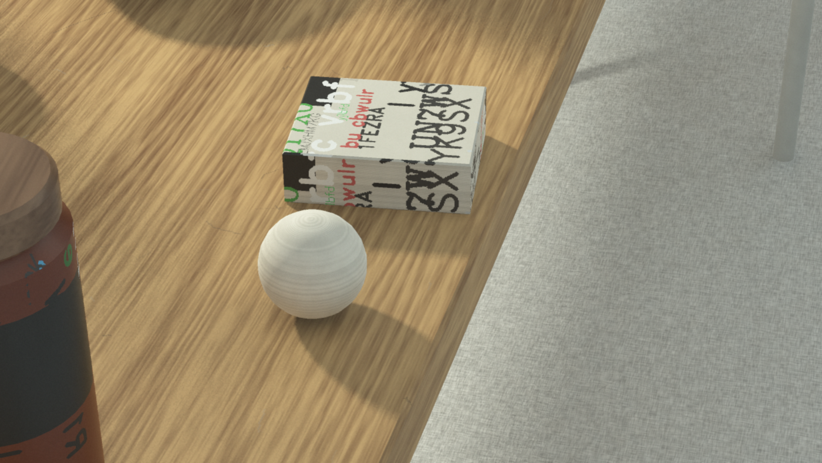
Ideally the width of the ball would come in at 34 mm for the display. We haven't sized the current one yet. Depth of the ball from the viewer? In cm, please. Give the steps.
True size: about 4.2 cm
Opposite edges: (258, 264), (366, 264)
Size in the image = 366 - 258 = 108 px
Focal length: about 1810 px
Depth = focal length * true size / size in the image = 1810 * 4.2 / 108 = 70.4 cm
